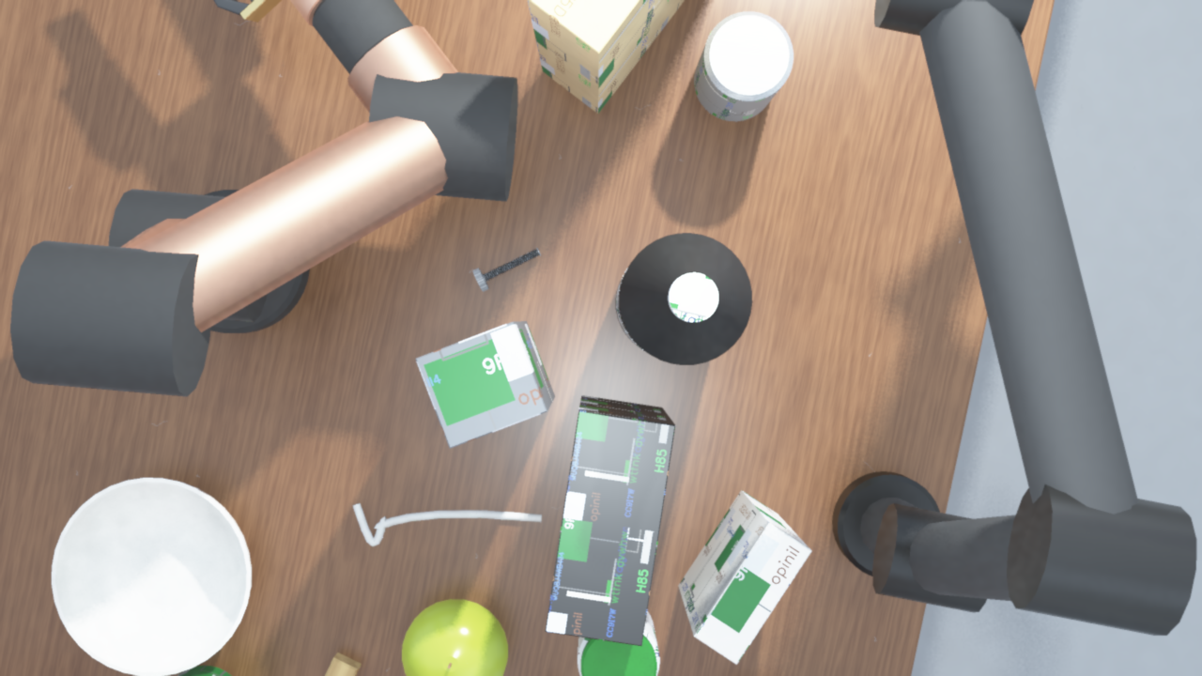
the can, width 0.064 m
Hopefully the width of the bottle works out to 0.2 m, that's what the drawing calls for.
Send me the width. 0.087 m
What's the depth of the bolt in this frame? 1.207 m
